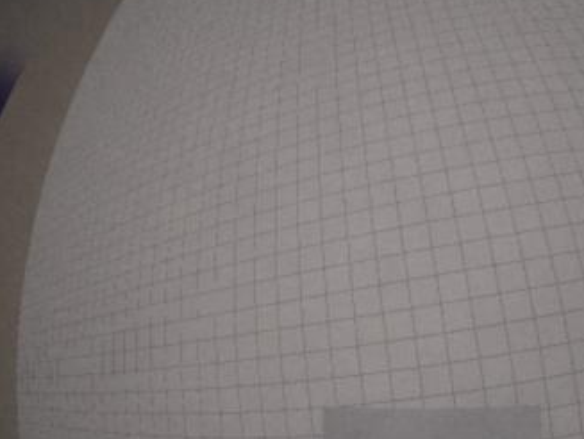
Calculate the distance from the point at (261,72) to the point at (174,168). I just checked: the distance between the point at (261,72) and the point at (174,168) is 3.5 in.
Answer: 3.5 in
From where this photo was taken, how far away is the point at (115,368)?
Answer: 9 in
